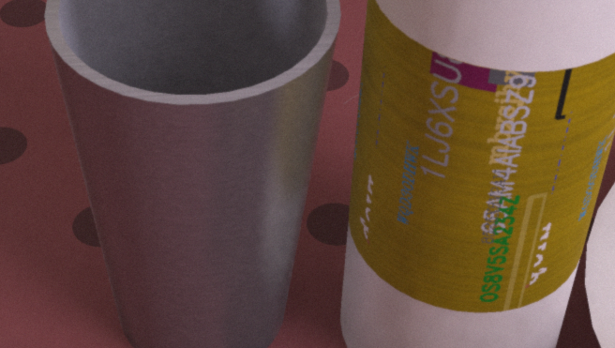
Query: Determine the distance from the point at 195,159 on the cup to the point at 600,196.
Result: about 0.167 m
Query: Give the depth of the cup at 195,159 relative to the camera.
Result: about 0.277 m
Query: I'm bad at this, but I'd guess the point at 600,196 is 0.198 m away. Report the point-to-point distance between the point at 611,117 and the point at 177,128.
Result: about 0.095 m
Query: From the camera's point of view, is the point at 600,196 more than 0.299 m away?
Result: yes
